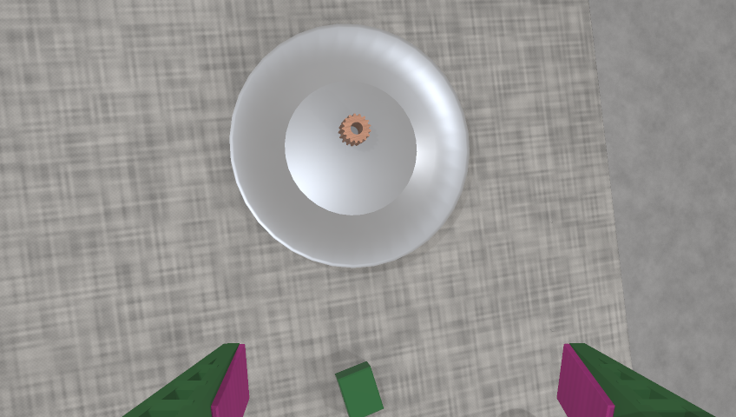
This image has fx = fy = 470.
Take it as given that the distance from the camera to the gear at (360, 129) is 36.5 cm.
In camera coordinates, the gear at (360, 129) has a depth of 36.5 cm.
